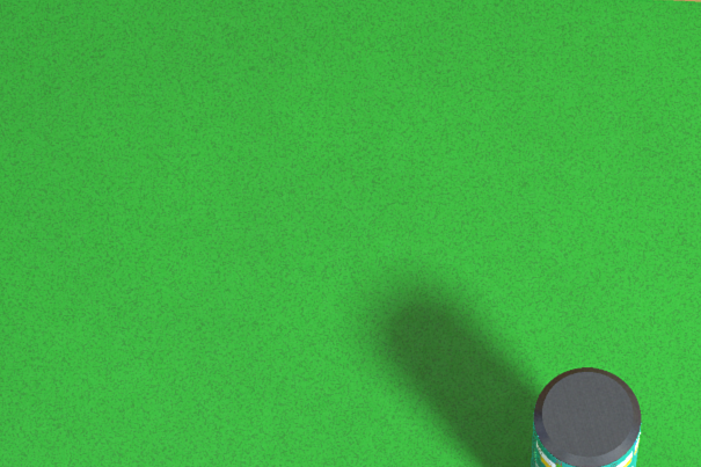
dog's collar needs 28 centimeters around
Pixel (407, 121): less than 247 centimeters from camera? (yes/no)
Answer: yes
